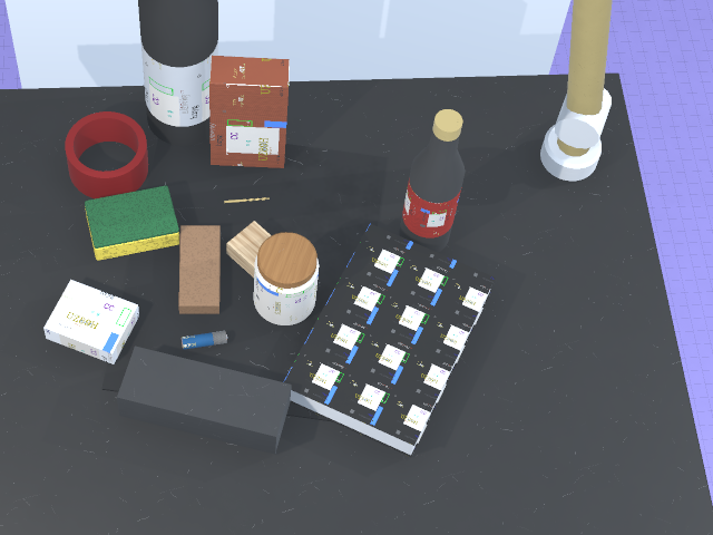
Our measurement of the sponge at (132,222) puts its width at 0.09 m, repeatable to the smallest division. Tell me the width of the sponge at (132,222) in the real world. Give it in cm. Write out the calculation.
Real size = 9.0 cm (your figure)
Answer: 9.0 cm
